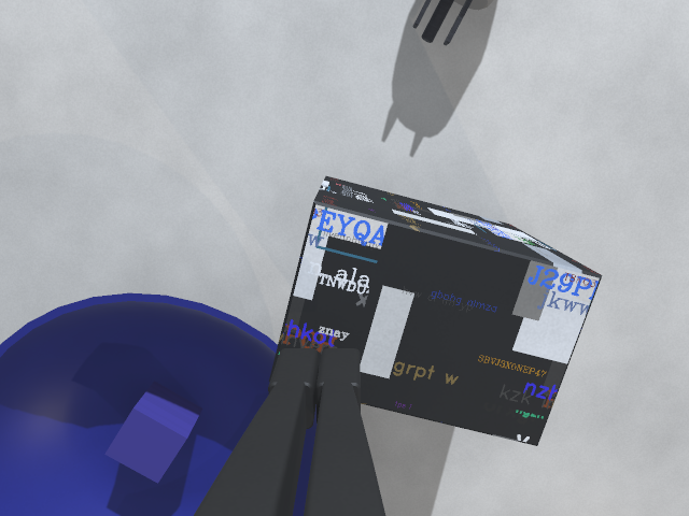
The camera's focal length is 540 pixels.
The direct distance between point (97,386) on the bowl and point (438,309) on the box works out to 170mm.
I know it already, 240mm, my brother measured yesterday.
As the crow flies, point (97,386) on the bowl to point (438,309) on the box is 240mm.
